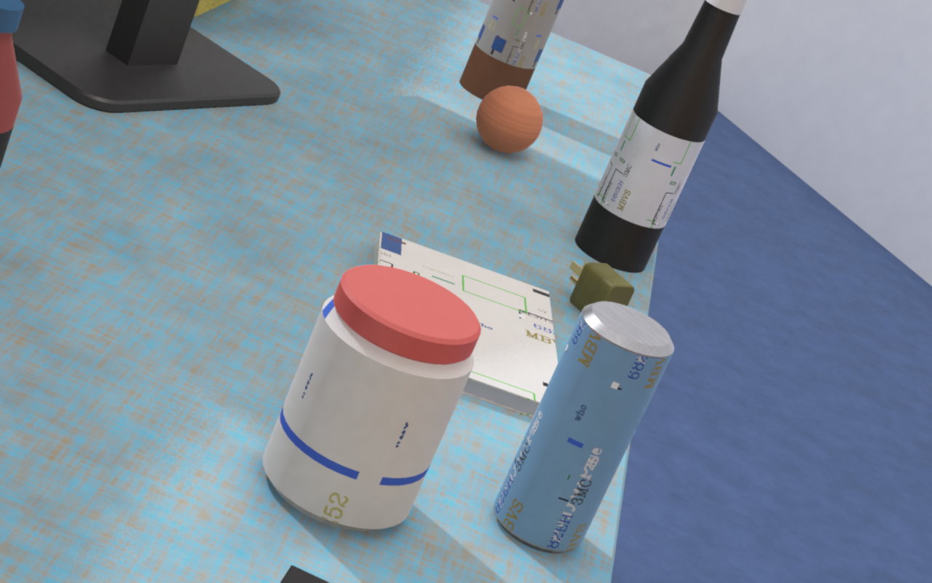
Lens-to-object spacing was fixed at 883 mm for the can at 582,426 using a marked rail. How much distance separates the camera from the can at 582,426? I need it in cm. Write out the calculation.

Distance from the camera = 88.3 cm (given)
There's nothing to calculate: the depth is 88.3 cm.
